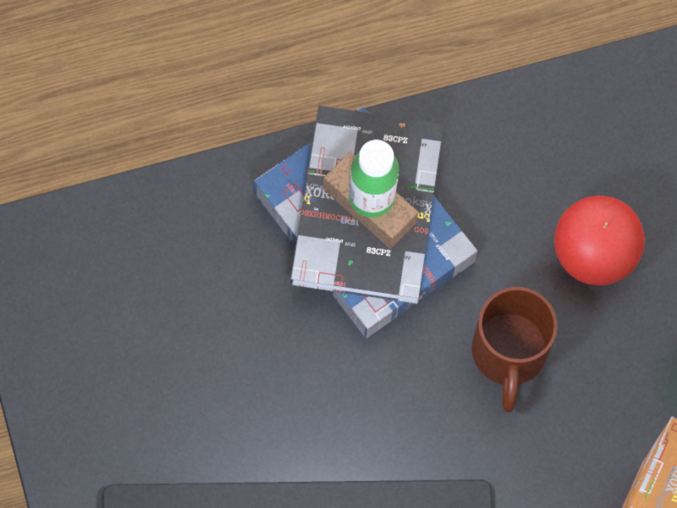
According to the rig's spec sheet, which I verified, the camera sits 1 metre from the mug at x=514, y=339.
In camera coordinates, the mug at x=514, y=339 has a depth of 1 metre.
